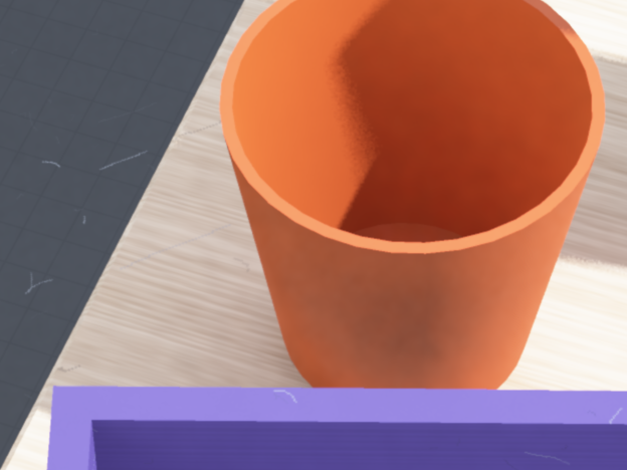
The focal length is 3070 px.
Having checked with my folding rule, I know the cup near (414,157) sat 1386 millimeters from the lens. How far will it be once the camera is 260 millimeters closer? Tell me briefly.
That comes to 1126 millimeters.
